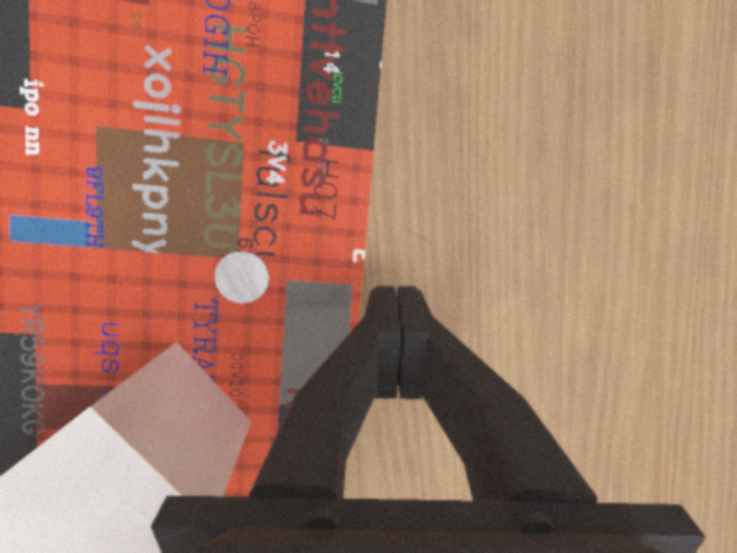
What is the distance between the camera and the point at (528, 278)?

181 mm

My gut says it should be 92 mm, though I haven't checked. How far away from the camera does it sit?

181 mm

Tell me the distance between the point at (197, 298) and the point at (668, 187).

237 mm

